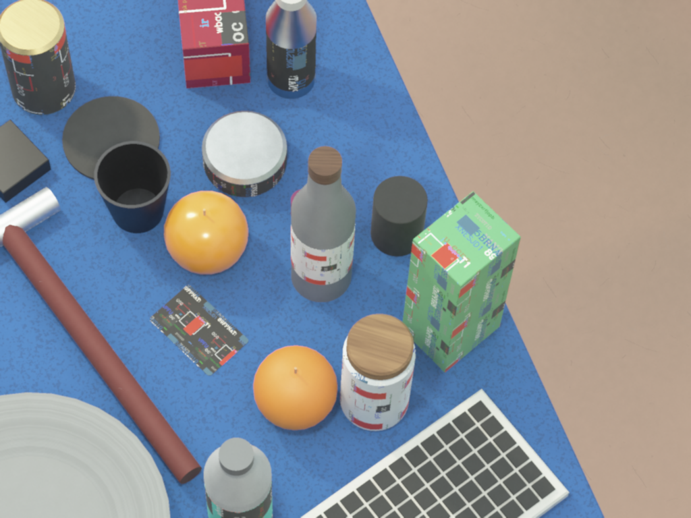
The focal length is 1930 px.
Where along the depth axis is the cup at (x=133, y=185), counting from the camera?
1.93 m
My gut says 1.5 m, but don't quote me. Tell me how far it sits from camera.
1.93 m
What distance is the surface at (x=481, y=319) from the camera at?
1.82 m
